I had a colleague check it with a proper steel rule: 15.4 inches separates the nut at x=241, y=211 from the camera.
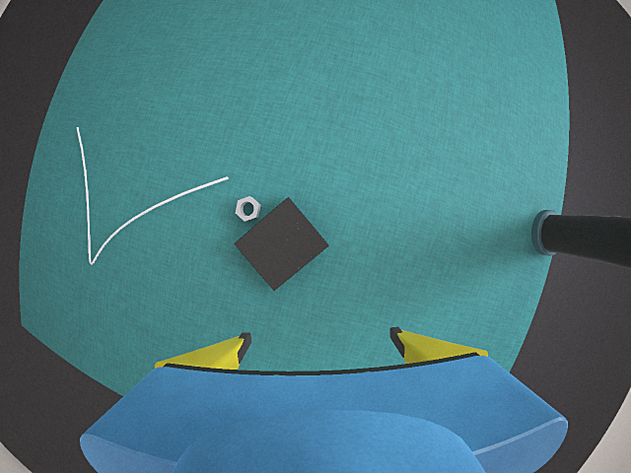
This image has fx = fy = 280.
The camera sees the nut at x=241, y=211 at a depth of 15.4 inches.
